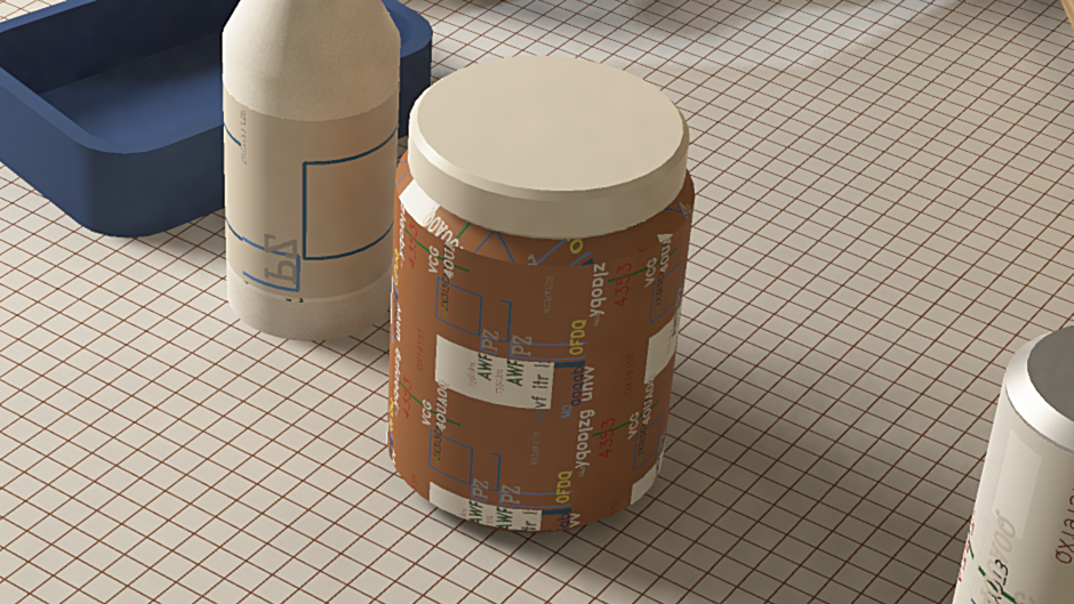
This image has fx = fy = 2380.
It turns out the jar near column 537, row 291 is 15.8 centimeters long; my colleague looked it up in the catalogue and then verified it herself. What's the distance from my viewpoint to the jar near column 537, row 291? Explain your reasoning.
True span = 15.8 cm, as given
Edge pixels: (533, 532), (549, 56)
Span in pixels = √((549 − 533)² + (532 − 56)²) = 476 px
Depth = focal length × true span / span in pixels = 2380 × 15.8 / 476 = 79.0 cm
